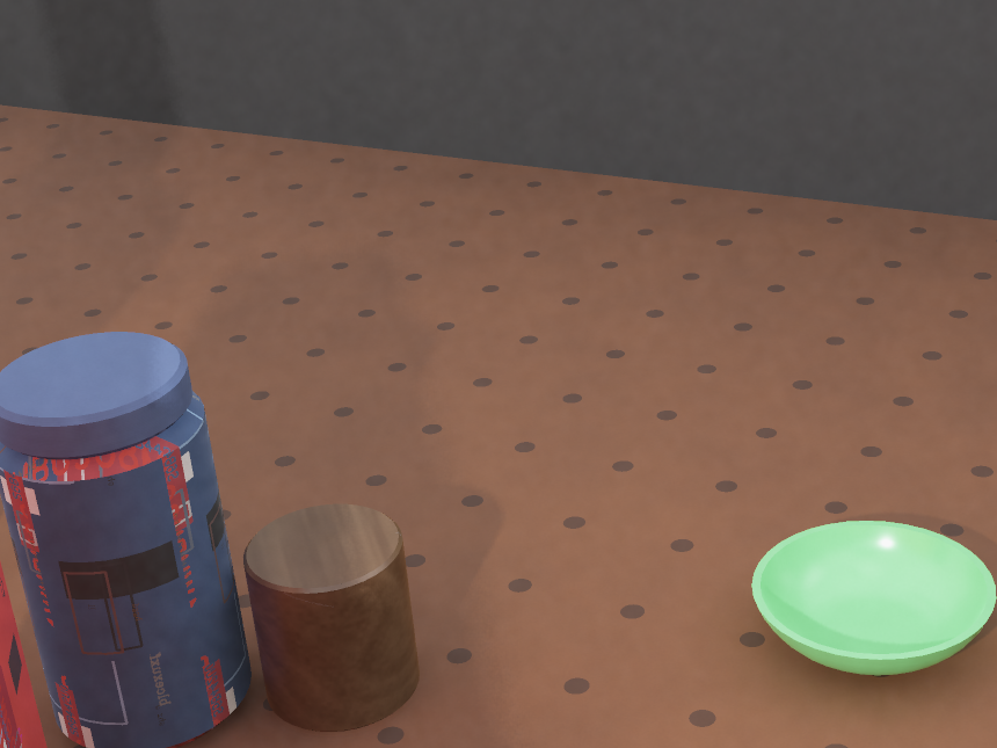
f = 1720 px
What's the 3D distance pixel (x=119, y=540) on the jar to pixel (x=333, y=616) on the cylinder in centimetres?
About 7.5 centimetres

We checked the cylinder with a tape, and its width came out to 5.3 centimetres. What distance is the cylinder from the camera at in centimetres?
About 56.8 centimetres

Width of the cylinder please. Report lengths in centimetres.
5.3 centimetres

